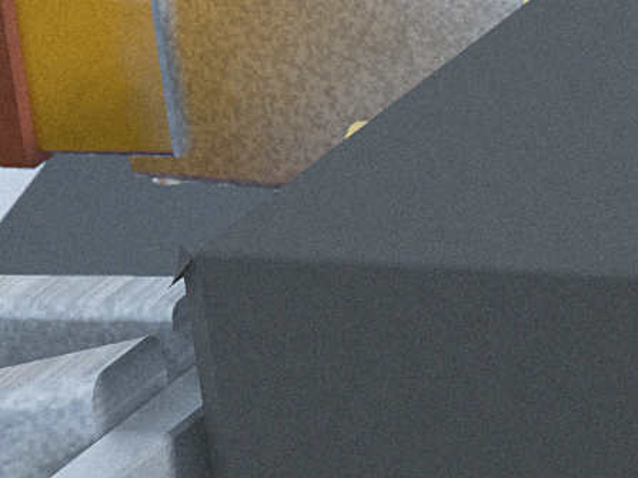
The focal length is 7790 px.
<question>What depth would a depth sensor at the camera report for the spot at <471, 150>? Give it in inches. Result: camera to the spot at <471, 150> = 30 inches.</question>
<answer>30 inches</answer>
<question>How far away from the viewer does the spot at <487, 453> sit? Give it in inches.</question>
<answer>29 inches</answer>
